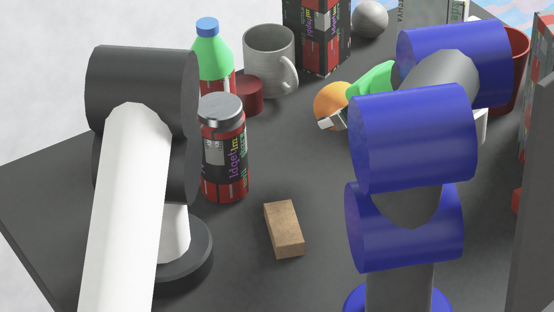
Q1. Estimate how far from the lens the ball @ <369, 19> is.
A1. approx. 1.733 meters

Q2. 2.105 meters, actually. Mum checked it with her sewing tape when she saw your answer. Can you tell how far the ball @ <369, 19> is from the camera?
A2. 2.105 meters

